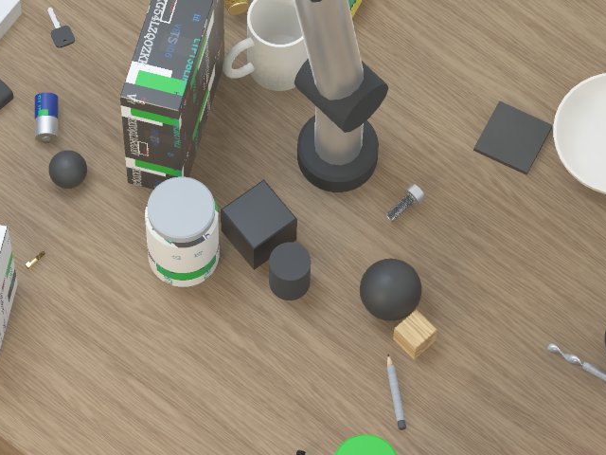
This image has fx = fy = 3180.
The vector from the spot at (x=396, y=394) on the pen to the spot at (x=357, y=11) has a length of 0.46 m.
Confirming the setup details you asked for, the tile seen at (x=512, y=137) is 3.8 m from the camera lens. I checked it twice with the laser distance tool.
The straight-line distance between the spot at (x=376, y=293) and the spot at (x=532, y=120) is 0.32 m.
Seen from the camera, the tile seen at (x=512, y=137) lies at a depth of 3.8 m.
